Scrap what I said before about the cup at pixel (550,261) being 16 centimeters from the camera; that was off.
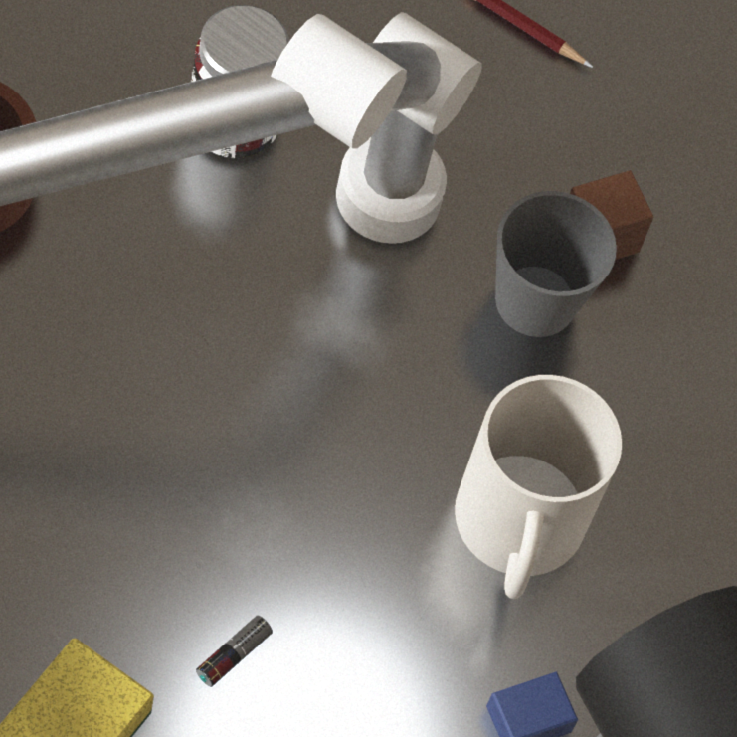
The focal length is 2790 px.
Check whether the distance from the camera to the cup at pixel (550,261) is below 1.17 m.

no

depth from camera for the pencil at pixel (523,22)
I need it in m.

It's about 1.87 m away.

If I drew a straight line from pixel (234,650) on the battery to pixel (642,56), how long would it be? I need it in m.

My estimate is 0.52 m.

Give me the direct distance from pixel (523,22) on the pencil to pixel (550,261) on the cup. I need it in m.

Approximately 0.19 m.

